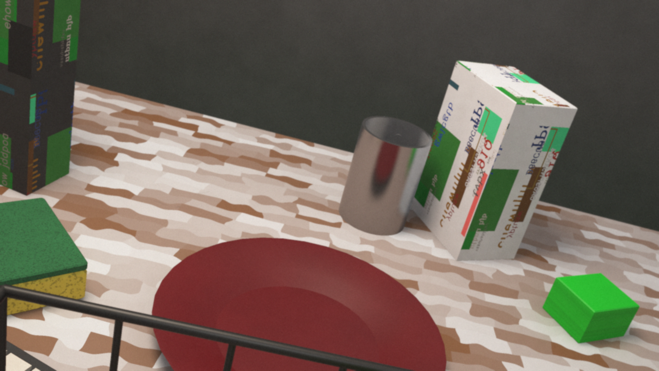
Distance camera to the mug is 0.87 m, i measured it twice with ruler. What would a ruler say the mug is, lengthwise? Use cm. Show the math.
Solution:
Distance ≈ 87.0 cm (your figure)
Edges: (364, 232), (401, 119)
Size in pixels = √((401 − 364)² + (232 − 119)²) = 119 px
Focal length ≈ 690 px
Actual size = distance × size in pixels / focal length = 87.0 × 119 / 690 = 15.0 cm
